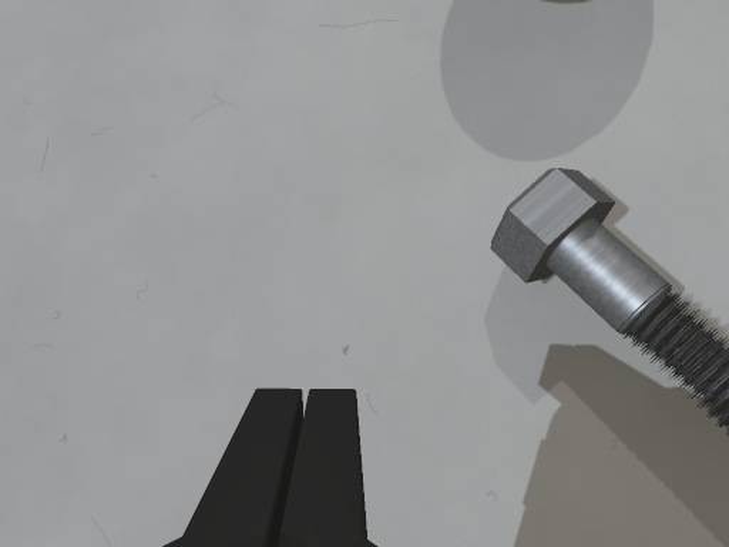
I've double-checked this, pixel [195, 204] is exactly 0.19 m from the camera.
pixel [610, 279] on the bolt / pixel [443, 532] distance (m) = 0.066
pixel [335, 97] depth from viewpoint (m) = 0.188
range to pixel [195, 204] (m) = 0.19
